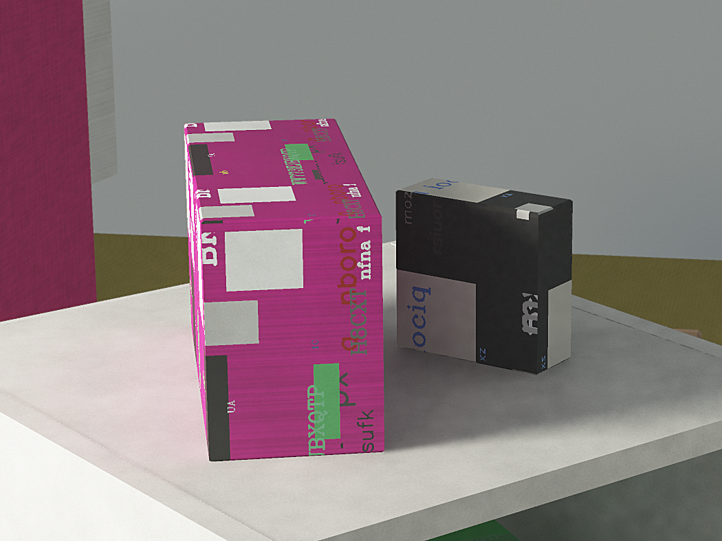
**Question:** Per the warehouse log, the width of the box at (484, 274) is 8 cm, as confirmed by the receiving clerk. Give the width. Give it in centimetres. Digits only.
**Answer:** 8

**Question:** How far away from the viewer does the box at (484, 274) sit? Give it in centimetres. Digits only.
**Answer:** 98

